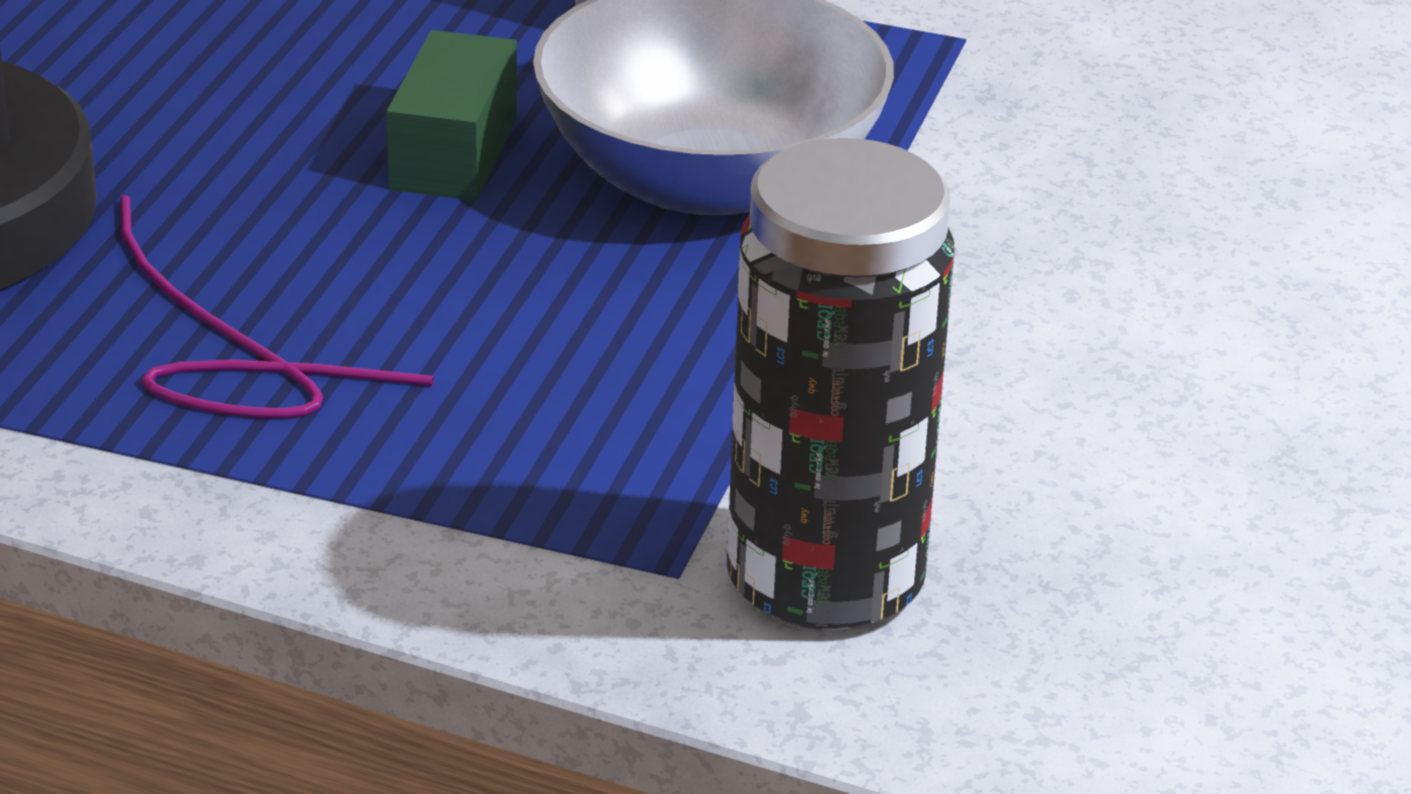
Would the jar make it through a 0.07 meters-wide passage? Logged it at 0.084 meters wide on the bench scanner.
no
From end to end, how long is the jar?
around 0.208 meters
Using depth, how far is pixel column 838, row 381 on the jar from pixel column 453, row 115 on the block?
around 0.401 meters
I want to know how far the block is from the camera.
around 1.608 meters
